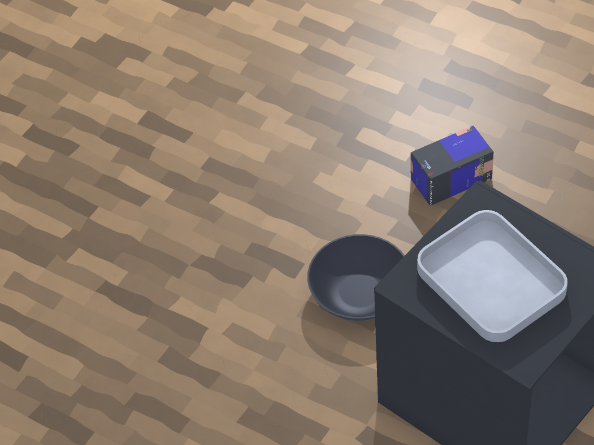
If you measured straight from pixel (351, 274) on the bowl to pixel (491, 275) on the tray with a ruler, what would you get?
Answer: 0.43 m.
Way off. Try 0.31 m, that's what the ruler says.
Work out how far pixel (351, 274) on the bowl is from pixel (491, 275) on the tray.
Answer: 0.31 m.
